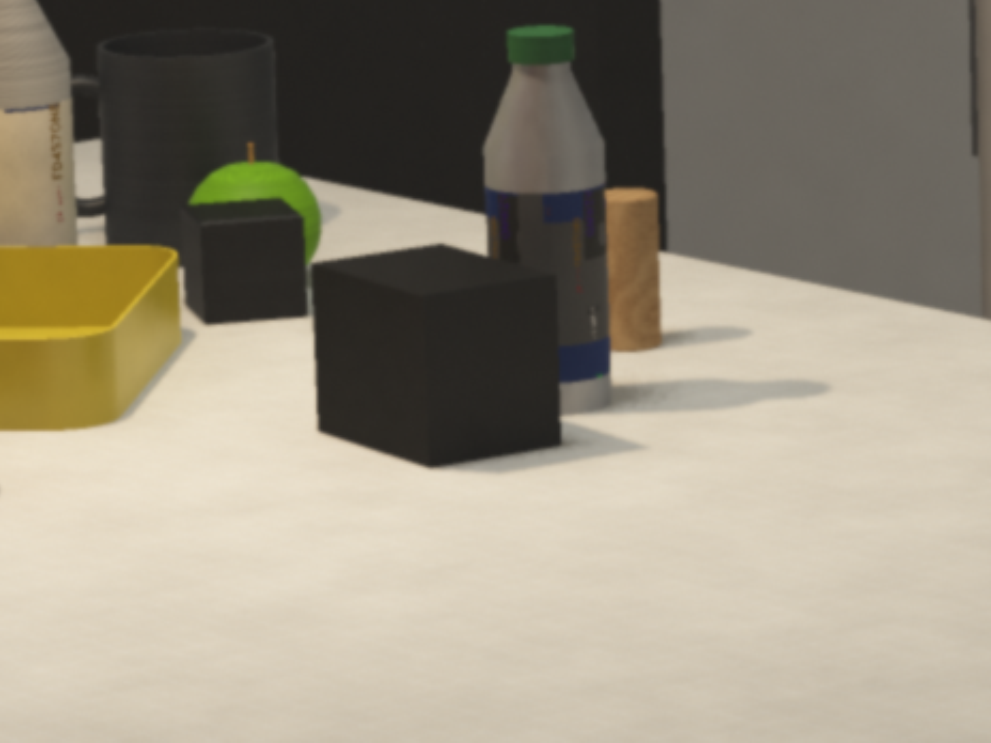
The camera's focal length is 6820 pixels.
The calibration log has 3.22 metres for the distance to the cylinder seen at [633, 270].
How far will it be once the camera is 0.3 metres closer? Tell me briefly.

Going by the figure you gave, it's 2.92 metres.

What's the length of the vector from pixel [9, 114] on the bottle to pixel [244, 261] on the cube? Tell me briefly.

Straight line: 0.13 metres.

